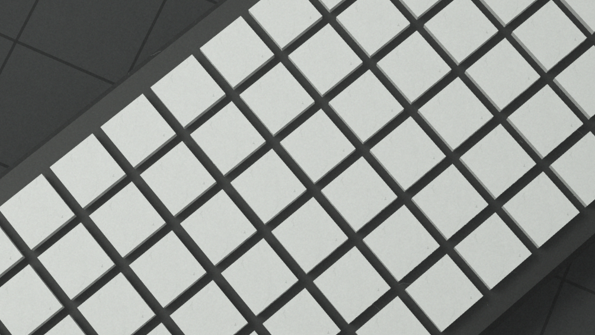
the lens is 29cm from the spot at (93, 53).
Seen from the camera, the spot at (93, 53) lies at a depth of 29cm.
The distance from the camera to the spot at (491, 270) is 27cm.
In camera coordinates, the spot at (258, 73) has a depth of 28cm.
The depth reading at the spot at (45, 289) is 27cm.
